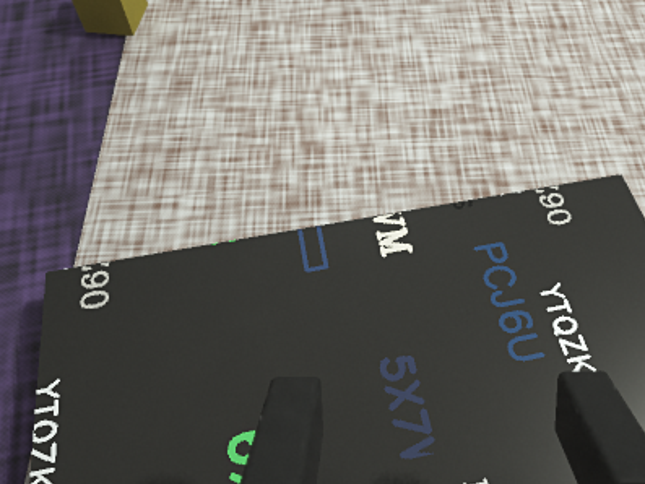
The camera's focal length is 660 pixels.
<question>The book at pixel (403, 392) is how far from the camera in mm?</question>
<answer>Roughly 179 mm.</answer>
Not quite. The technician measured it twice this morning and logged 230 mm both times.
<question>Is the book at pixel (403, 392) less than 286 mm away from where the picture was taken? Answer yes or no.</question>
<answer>Yes.</answer>
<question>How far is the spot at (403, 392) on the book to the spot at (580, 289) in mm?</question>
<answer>Roughly 79 mm.</answer>
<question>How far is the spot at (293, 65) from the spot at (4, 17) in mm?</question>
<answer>Roughly 165 mm.</answer>
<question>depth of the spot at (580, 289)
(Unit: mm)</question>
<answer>Roughly 246 mm.</answer>
